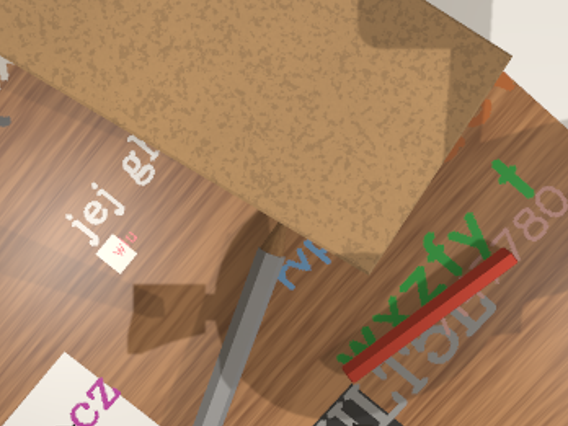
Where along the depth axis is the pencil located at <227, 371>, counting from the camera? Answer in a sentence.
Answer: Relative to the camera, the pencil located at <227, 371> sits at a depth of 20.5 centimeters.
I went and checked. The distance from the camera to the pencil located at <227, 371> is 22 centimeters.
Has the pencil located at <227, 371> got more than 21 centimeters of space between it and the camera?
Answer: Yes.
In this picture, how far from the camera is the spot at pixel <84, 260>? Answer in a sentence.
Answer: The z-distance from the camera to the spot at pixel <84, 260> is 21.7 centimeters.
